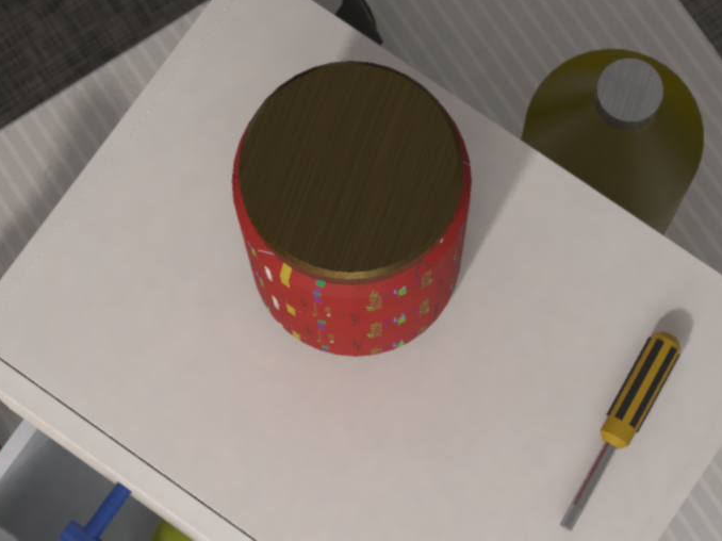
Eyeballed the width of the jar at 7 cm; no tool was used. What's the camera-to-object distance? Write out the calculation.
Physical size ≈ 8.7 cm
Edges: (242, 237), (471, 177)
Size in pixels = √((471 − 242)² + (237 − 177)²) = 237 px
Focal length ≈ 2350 px
Distance = focal length × physical size ÷ size in pixels = 2350 × 8.7 ÷ 237 = 86.3 cm
